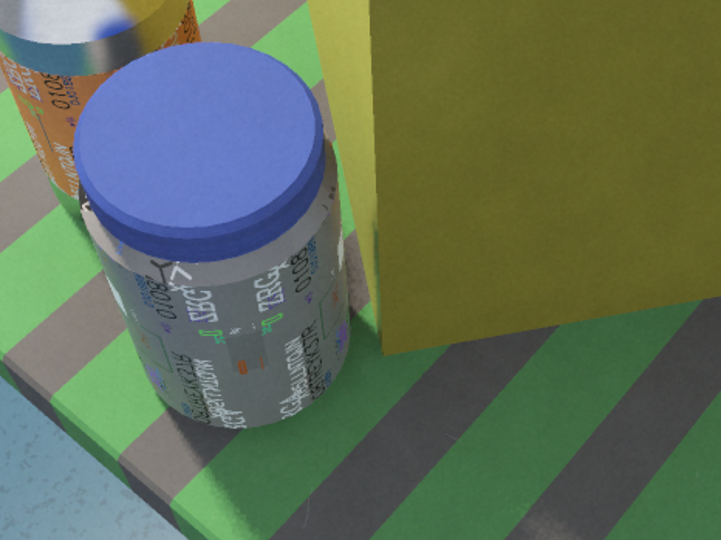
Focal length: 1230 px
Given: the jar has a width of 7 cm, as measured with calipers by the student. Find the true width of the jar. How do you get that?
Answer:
Actual size ~ 7.0 cm (your figure)
So the width is 7.0 cm.
